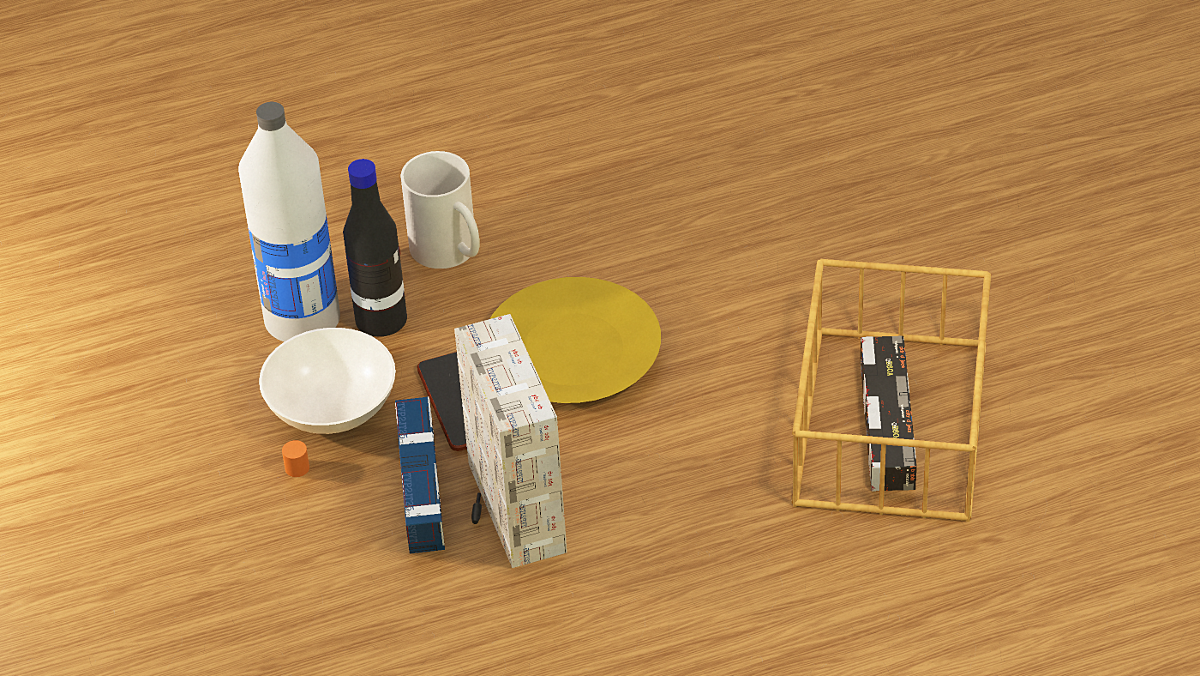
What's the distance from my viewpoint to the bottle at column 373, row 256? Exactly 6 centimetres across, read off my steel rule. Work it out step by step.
Real size ≈ 6.0 cm (as stated)
Endpoints: (346, 251), (398, 244)
Apparent size = √((398 − 346)² + (251 − 244)²) = 52 px
Focal length ≈ 2970 px
Depth = focal length × real size / apparent size = 2970 × 6.0 / 52 = 342.7 cm
